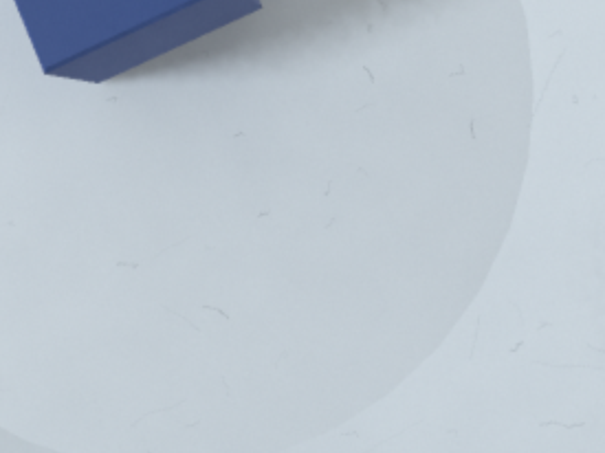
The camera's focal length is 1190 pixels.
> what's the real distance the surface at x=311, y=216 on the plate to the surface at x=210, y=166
~2 cm
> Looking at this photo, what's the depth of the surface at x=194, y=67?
~21.6 cm
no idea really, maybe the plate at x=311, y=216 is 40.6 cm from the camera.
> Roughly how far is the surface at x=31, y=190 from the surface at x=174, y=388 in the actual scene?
~4.6 cm
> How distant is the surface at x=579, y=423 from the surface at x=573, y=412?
~0.2 cm
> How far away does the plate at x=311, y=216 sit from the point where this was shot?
~21.6 cm
